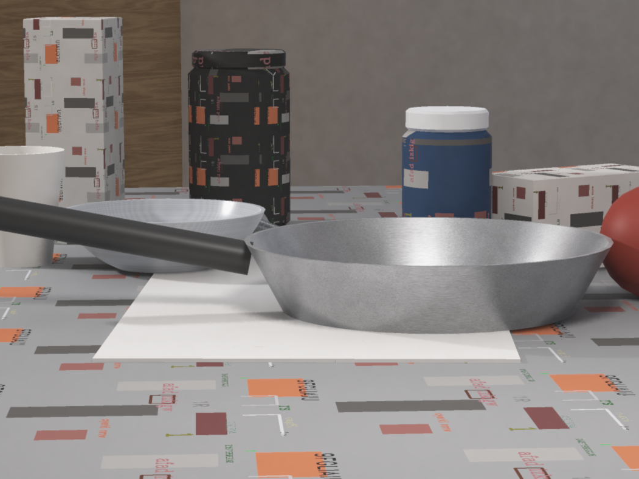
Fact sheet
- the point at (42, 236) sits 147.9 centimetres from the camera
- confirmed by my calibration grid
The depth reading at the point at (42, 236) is 147.9 centimetres.
